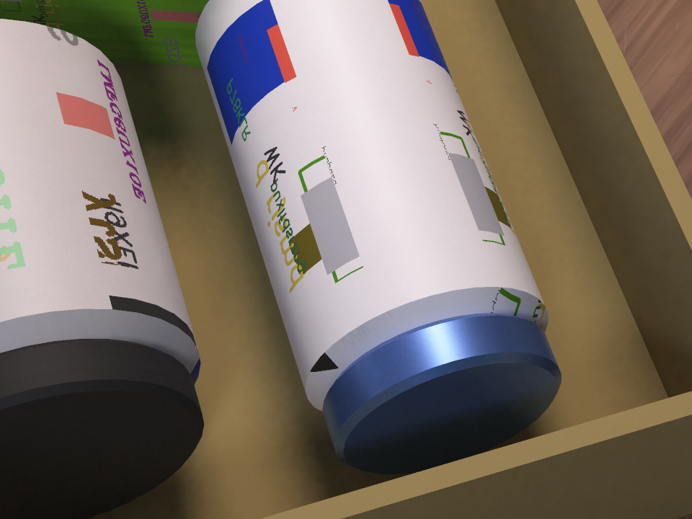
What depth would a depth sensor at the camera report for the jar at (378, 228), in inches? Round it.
17
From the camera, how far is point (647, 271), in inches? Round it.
19
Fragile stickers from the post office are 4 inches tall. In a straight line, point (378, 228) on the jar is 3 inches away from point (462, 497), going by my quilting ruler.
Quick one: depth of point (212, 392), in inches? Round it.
20
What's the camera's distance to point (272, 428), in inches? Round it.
19
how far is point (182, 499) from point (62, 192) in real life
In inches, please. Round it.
4
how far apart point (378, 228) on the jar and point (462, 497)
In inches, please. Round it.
3
